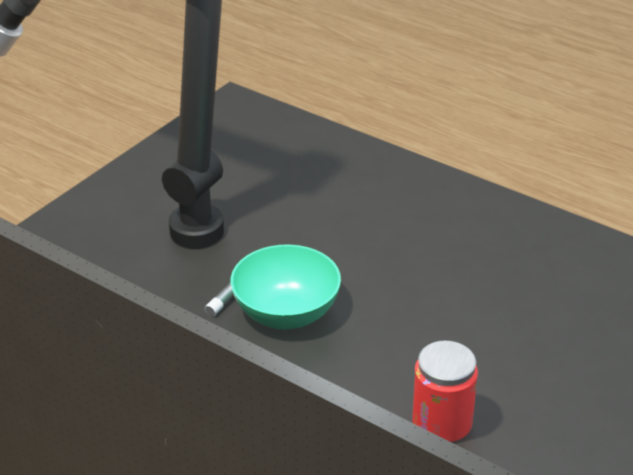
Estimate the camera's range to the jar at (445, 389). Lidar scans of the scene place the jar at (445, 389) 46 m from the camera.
About 1.75 m, going by the photo. Is 46 m a typo?
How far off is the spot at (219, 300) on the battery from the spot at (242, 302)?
Around 0.08 m.
